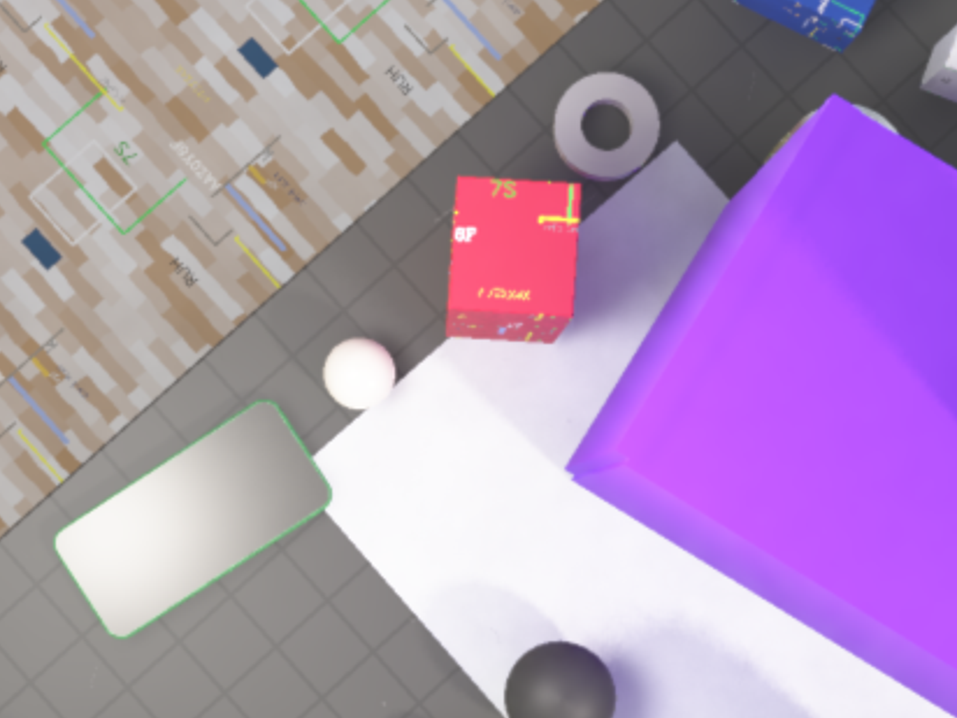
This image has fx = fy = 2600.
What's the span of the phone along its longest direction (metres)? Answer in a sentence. That's around 0.16 m.
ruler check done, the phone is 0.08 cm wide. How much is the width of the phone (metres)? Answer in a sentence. I think there's been a mix-up: it looks like 0.08 m, not 0.08 cm.
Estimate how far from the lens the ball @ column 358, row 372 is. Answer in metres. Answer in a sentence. It's 1.55 m away.
